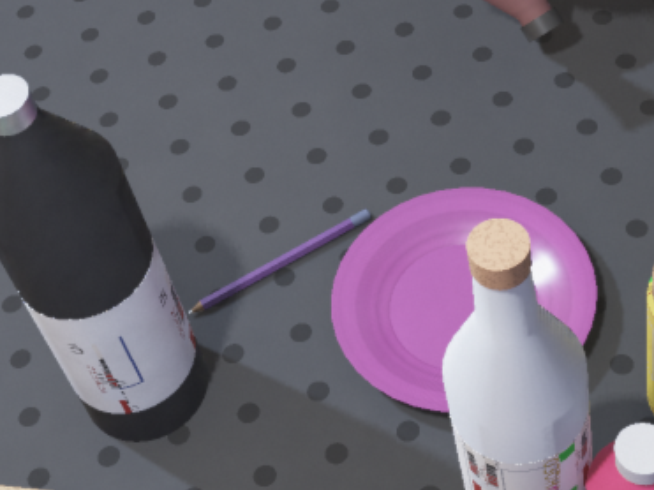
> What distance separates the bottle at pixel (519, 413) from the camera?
799 millimetres
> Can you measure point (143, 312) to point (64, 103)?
345 millimetres
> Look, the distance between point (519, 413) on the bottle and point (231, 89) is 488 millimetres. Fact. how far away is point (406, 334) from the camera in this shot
1030 millimetres
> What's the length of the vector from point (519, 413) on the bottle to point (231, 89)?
488 millimetres
